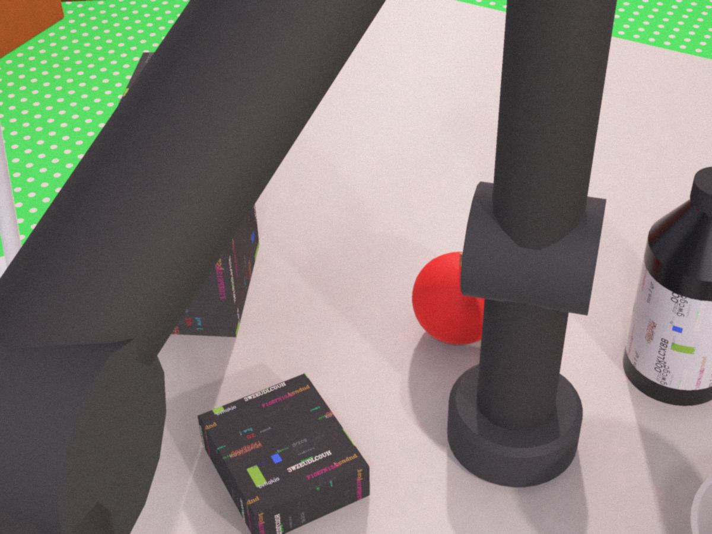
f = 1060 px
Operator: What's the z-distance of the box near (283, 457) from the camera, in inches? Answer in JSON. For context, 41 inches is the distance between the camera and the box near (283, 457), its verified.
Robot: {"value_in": 41}
